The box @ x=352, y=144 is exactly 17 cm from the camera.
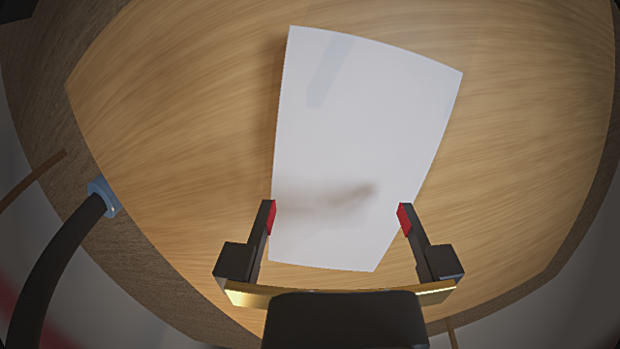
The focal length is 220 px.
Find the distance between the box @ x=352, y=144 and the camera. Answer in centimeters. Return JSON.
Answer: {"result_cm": 17}
